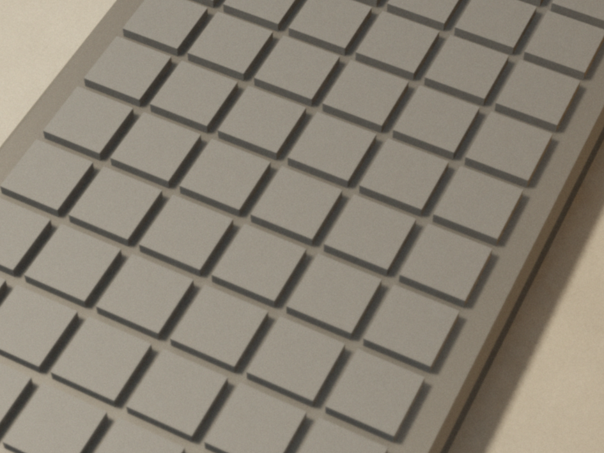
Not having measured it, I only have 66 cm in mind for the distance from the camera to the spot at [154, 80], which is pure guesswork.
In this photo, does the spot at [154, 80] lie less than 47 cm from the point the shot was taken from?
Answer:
Yes.
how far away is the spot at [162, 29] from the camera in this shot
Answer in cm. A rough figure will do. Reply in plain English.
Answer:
The depth is 39 cm.
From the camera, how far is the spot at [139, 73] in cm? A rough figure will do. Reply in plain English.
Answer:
The spot at [139, 73] sits about 38 cm away.
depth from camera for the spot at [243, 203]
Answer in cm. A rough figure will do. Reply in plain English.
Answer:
Close to 36 cm.
